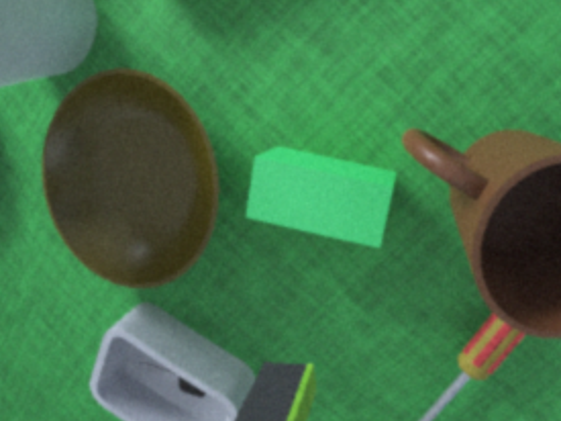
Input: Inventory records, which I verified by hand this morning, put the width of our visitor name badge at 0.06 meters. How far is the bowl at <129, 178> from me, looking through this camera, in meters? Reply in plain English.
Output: Roughly 0.31 meters from the viewpoint.
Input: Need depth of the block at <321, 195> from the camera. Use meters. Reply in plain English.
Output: The depth is 0.24 meters.
